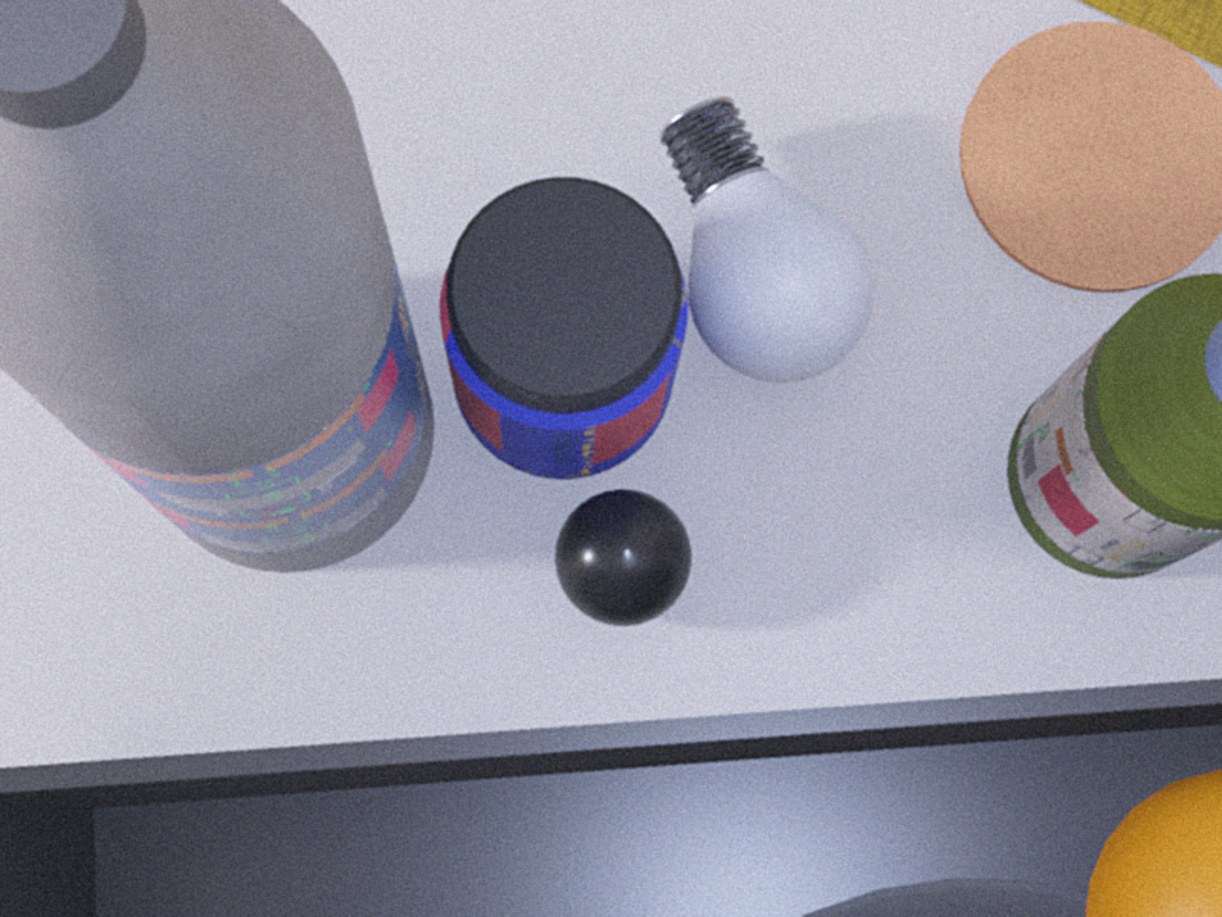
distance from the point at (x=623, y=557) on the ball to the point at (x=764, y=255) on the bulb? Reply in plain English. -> 9.3 cm
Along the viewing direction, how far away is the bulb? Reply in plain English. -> Roughly 57.6 cm.
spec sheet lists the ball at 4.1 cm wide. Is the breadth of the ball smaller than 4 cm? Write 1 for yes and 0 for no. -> 0
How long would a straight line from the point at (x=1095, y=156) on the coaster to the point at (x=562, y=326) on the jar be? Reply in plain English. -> I get 21.9 cm.
